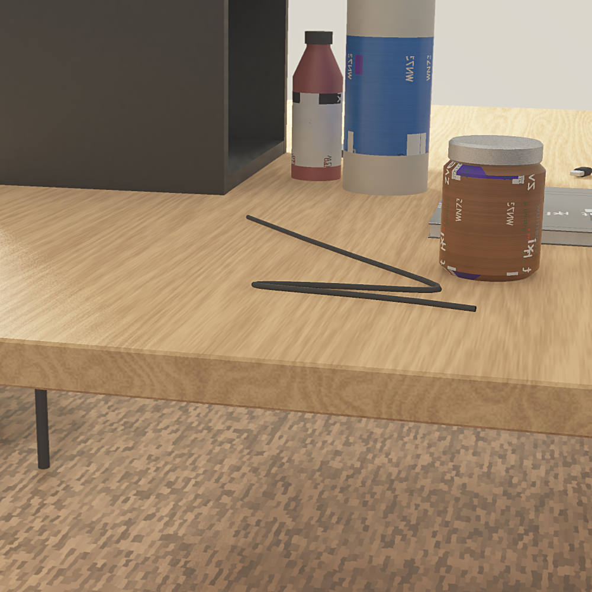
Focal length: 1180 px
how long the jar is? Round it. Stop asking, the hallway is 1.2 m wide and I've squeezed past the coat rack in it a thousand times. 0.11 m
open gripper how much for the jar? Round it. 0.07 m
